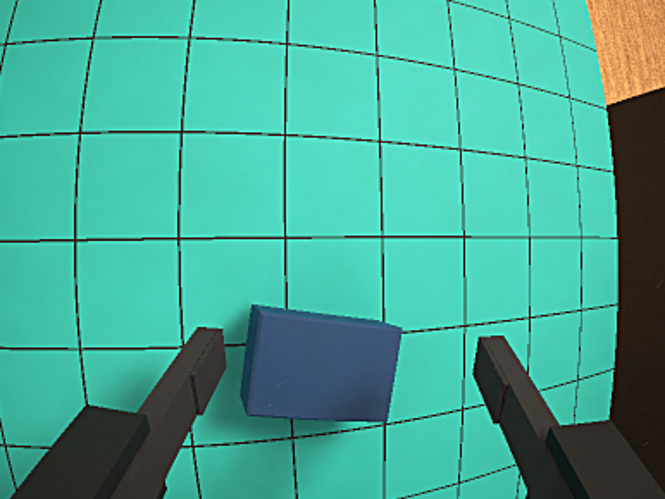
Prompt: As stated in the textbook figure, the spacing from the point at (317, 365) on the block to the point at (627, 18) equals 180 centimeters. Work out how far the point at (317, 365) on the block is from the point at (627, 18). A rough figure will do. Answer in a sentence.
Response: In the real scene, the point at (317, 365) on the block and the point at (627, 18) are separated by 180 centimeters, point to point.

